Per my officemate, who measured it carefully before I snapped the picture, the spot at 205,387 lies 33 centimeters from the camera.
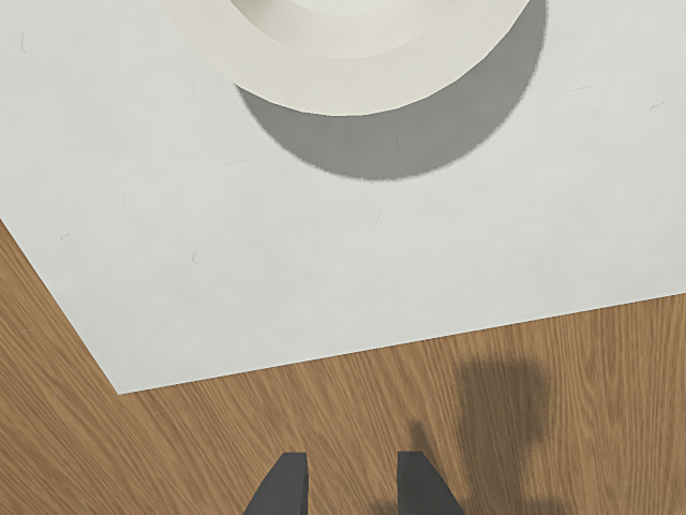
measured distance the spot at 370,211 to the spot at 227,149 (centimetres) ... 6.5
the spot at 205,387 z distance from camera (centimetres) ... 33
